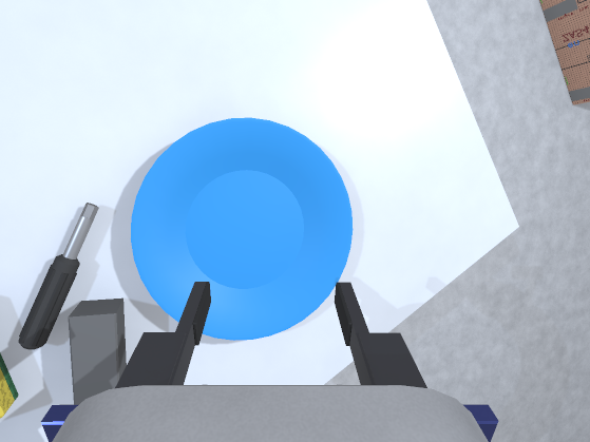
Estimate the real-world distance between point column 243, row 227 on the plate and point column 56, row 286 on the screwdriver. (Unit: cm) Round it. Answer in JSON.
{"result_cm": 14}
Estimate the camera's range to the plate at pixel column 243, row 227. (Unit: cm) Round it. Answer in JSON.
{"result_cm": 29}
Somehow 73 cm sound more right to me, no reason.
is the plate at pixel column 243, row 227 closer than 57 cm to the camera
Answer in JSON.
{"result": true}
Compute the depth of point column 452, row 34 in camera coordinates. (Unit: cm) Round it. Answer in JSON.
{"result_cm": 136}
